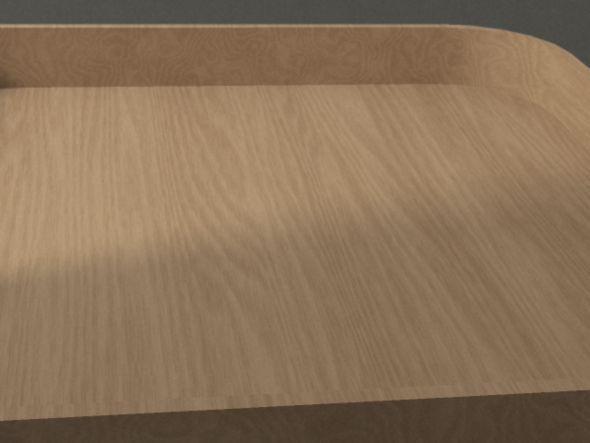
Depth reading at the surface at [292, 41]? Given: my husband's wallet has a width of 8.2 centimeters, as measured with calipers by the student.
Approximately 51.9 centimeters.

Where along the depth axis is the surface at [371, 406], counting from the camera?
Approximately 25.5 centimeters.

